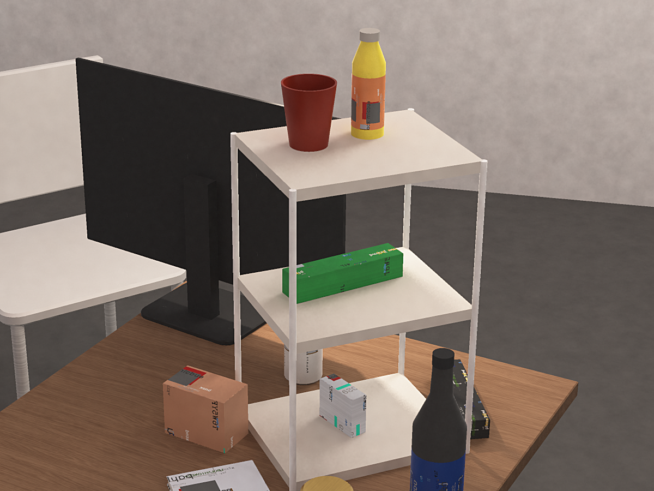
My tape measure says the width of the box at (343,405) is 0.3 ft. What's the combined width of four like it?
1.2 ft
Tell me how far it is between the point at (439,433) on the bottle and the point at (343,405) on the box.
1.1 ft
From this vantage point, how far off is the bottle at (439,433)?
6.4 ft
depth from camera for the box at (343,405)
7.4 ft
